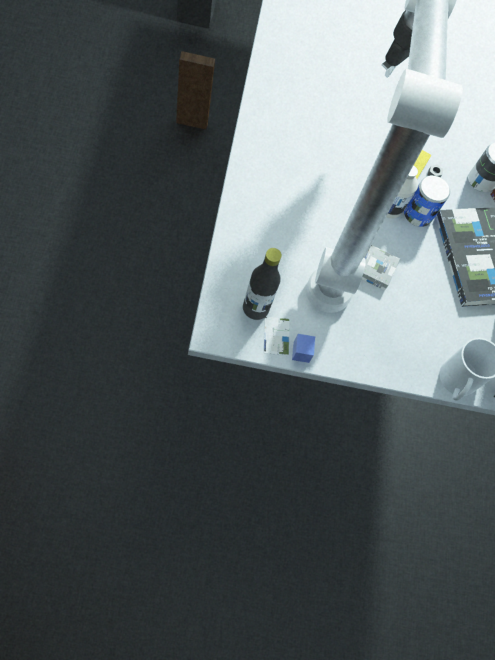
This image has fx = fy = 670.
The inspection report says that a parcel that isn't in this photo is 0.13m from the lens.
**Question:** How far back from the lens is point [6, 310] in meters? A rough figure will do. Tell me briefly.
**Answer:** Point [6, 310] sits about 2.4m away.

